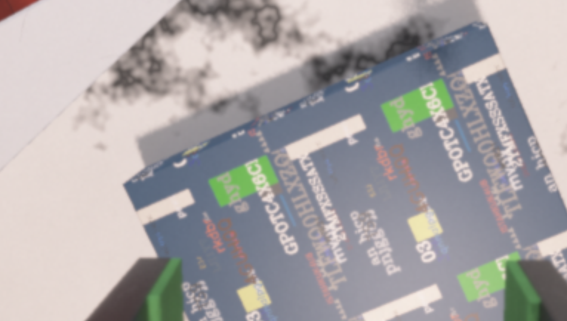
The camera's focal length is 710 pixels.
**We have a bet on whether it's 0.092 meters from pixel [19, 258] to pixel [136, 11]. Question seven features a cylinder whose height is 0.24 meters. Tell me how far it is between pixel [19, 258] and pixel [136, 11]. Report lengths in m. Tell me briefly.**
That's roughly 0.124 meters.

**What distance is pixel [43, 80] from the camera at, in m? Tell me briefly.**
Pixel [43, 80] sits about 0.315 meters away.

